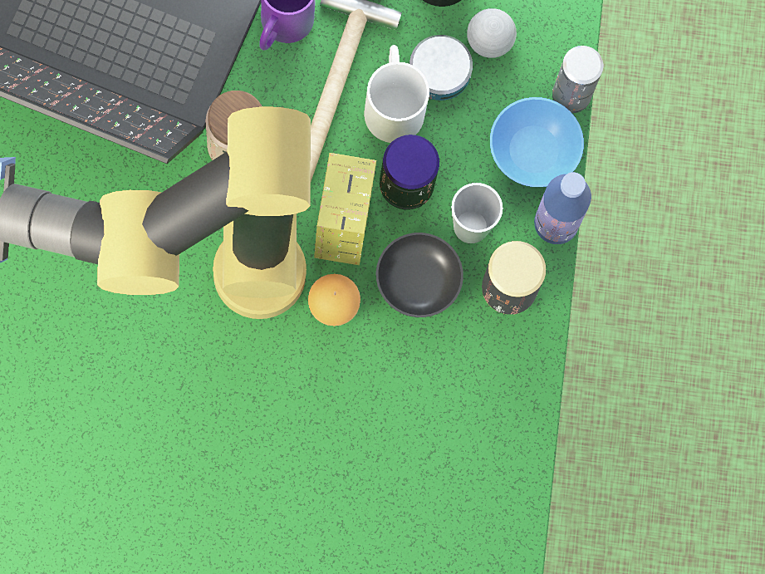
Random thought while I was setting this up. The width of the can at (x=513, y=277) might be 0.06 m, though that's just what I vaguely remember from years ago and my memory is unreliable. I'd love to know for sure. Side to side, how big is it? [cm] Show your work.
Depth ~ 325.9 cm
Edge pixels: (487, 266), (539, 289)
Apparent span = sqrt((539 - 487)**2 + (289 - 266)**2) = 57 px
Focal length ~ 2530 px
Physical span = depth * apparent span / focal length = 325.9 * 57 / 2530 = 7.3 cm
